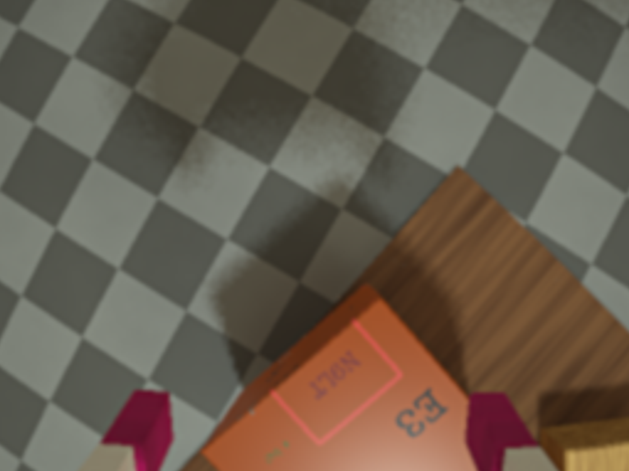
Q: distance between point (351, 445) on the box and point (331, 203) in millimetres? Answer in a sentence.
Point (351, 445) on the box and point (331, 203) are 135 millimetres apart.
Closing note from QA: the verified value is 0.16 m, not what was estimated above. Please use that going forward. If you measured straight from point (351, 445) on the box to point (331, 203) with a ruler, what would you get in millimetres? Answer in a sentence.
Point (351, 445) on the box and point (331, 203) are 160 millimetres apart.
